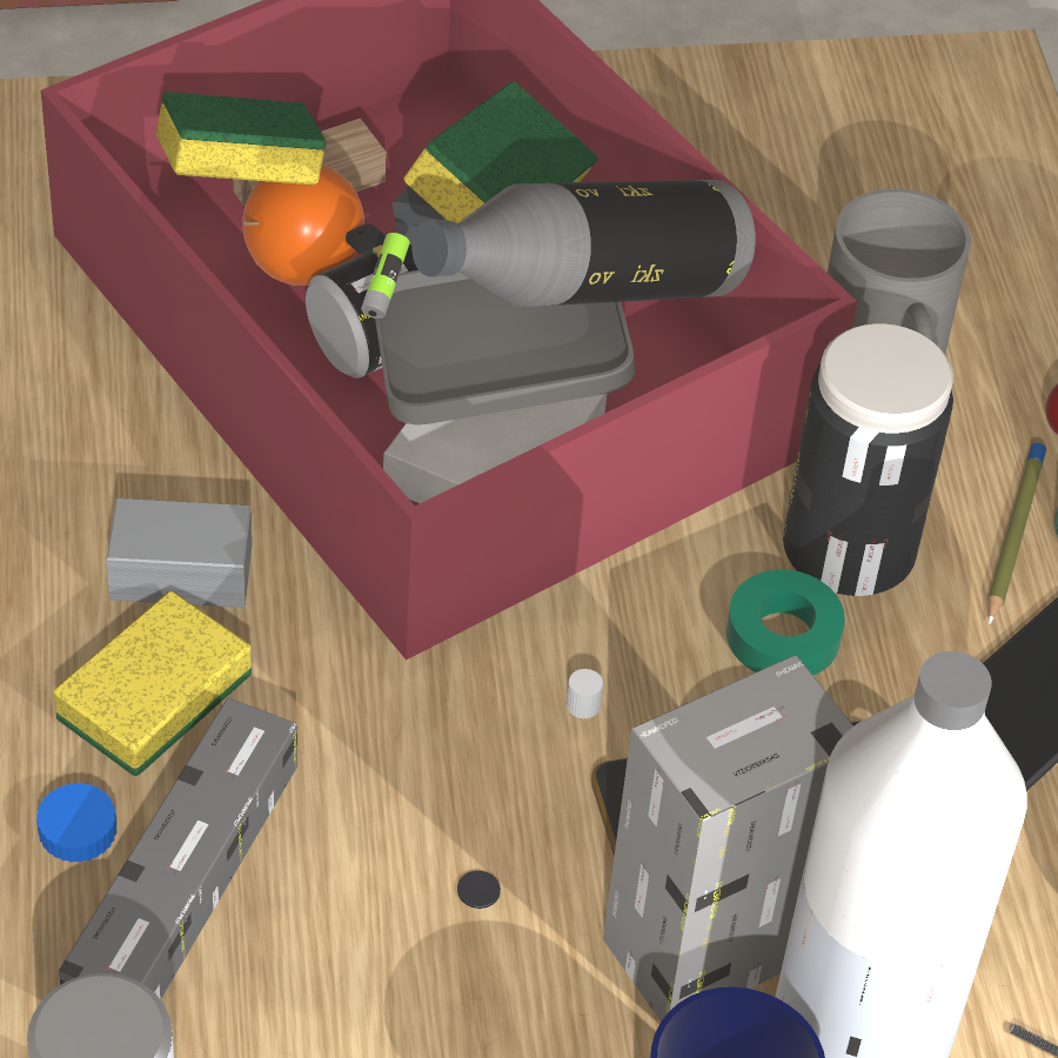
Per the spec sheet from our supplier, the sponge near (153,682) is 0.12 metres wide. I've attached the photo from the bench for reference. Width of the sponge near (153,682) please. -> 0.12 metres.
